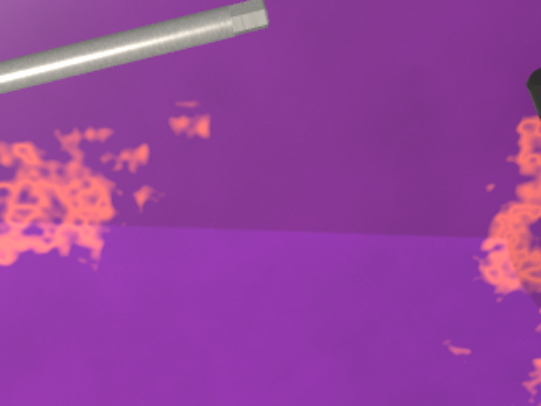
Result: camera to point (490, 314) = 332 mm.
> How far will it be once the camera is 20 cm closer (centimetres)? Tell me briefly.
Going by the figure you gave, it's 13.2 cm.
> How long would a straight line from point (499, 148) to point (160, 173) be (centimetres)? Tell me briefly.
Straight line: 10.7 cm.
